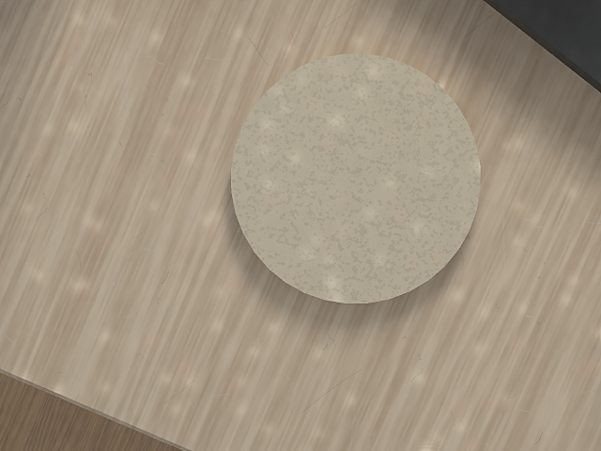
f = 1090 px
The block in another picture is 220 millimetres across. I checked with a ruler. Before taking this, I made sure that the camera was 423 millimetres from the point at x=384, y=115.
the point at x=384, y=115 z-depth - 423 millimetres
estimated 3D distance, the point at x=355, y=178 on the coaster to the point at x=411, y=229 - 29 millimetres
